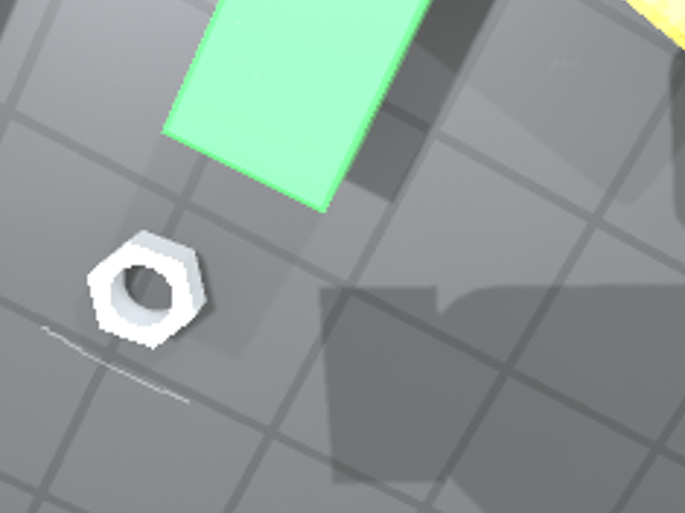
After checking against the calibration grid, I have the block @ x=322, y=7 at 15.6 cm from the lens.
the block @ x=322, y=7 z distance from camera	15.6 cm
